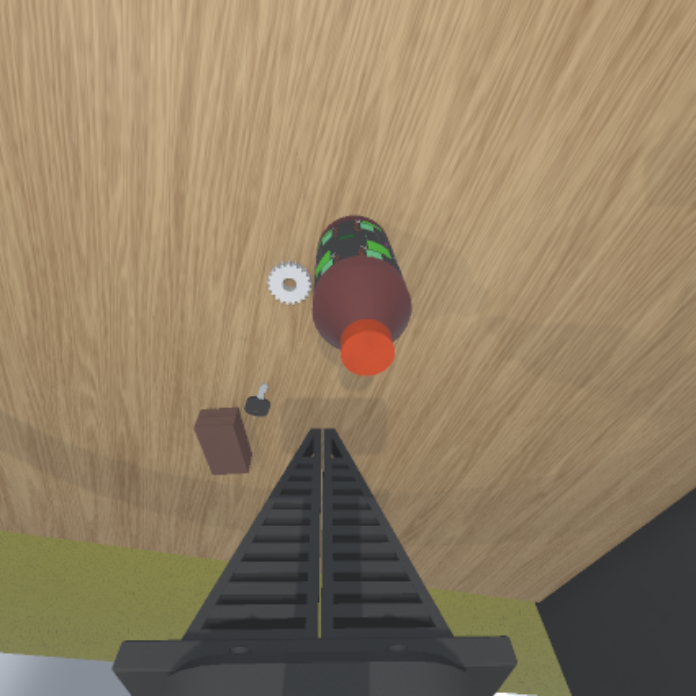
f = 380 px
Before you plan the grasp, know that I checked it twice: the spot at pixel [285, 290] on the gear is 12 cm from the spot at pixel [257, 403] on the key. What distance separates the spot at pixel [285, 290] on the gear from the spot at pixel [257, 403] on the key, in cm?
12
